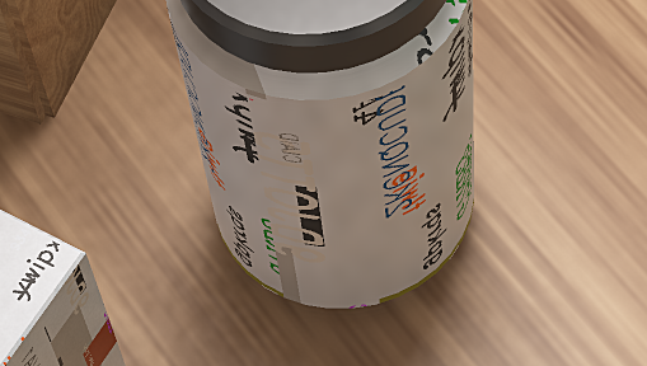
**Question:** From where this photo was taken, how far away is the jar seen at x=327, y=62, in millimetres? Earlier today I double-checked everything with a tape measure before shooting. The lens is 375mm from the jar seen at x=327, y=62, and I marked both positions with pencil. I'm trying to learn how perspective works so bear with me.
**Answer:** 375mm

